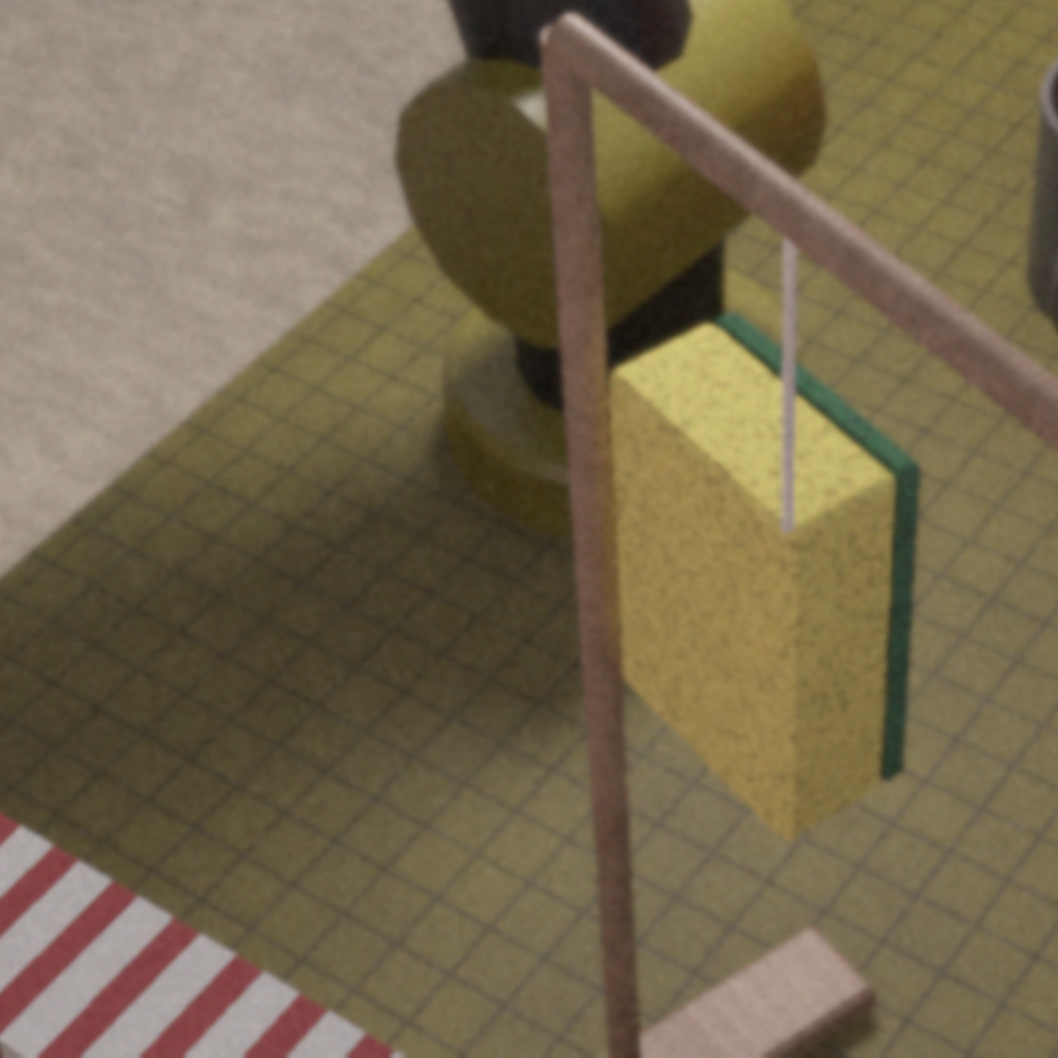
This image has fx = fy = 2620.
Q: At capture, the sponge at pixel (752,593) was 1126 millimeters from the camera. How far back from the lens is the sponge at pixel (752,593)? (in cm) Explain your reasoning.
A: Distance from the camera ~ 112.6 cm (your figure)
No estimate is needed, so the answer is 112.6 cm.
